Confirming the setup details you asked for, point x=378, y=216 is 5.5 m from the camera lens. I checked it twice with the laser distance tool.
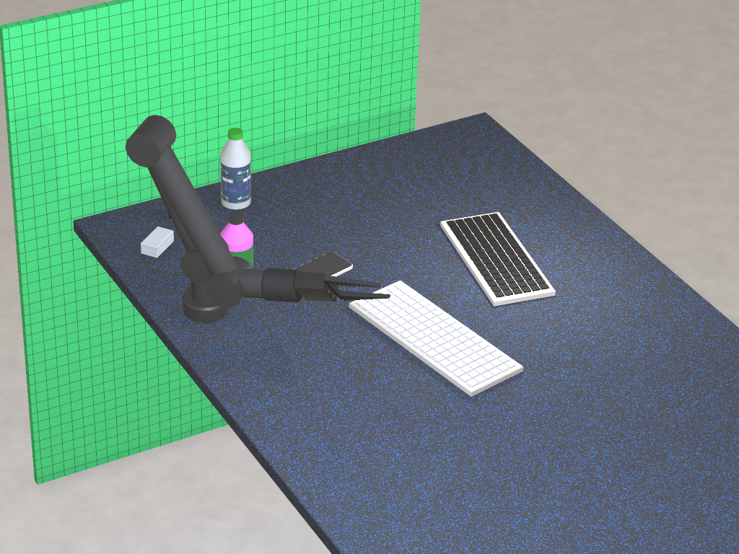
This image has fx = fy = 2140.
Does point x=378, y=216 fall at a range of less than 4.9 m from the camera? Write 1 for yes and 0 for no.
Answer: 0
